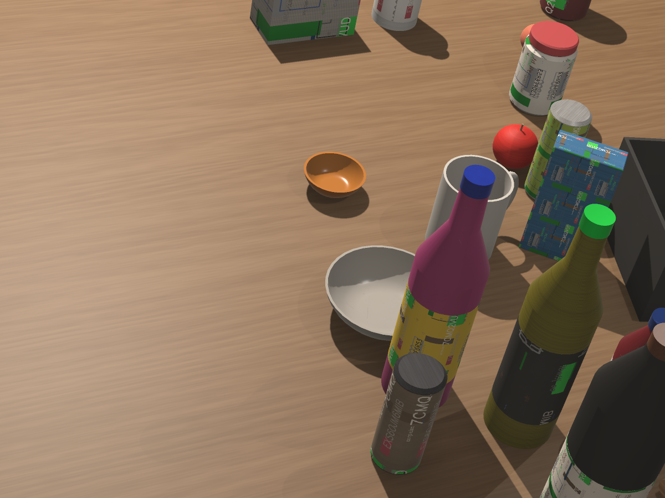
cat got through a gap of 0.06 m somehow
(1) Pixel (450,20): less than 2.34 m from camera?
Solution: Yes.
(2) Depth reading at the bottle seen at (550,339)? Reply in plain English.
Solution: The depth is 1.28 m.
